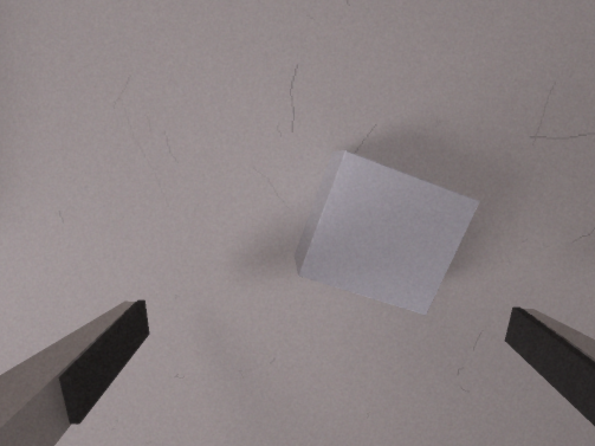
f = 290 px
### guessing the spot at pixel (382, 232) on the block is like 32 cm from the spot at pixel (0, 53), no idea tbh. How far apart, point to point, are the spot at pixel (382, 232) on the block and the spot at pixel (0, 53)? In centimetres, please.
12.7 cm.

